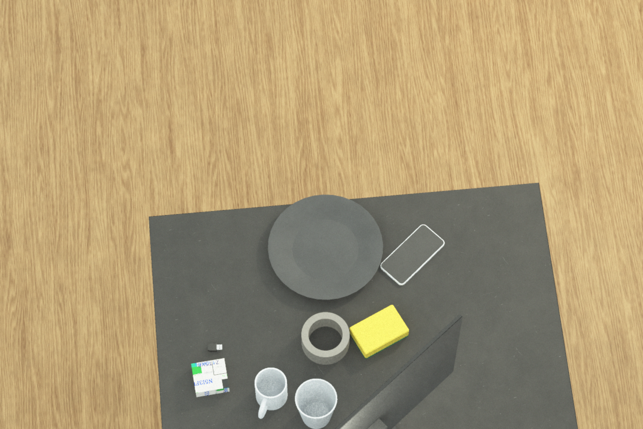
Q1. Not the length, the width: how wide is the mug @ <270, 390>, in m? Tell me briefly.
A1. The true width of the mug @ <270, 390> is 0.07 m.

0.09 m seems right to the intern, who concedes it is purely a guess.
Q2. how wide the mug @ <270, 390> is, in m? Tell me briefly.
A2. The physical width of the mug @ <270, 390> comes out to 0.07 m.

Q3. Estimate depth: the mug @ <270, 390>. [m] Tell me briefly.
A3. Along the camera's viewing axis, the mug @ <270, 390> is 4.23 m out.

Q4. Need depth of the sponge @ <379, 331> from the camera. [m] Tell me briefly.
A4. The depth of the sponge @ <379, 331> is 4.26 m.

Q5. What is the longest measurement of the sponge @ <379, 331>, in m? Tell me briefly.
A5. Along its longest axis, the sponge @ <379, 331> measures 0.12 m.

